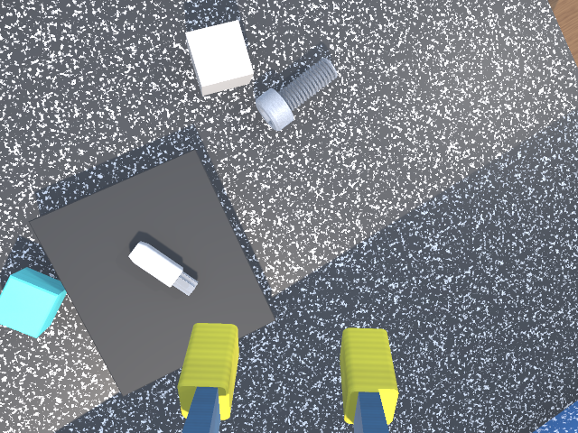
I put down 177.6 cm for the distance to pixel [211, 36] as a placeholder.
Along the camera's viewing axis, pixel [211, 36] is 35.2 cm out.
